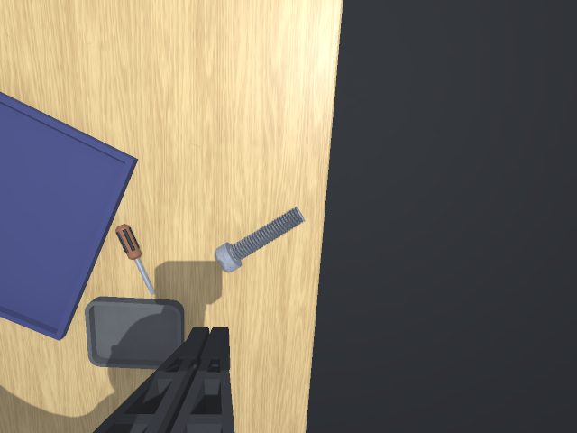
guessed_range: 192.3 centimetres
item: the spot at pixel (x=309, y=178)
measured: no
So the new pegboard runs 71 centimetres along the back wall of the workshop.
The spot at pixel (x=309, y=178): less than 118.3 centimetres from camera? Yes
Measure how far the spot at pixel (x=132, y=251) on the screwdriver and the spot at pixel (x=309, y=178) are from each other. 20.9 centimetres
